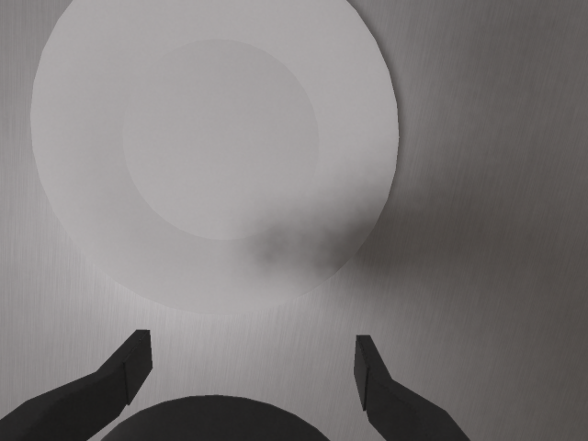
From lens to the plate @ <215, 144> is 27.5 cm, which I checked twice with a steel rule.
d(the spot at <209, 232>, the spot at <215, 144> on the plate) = 7.1 cm.
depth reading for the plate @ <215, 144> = 27.5 cm.
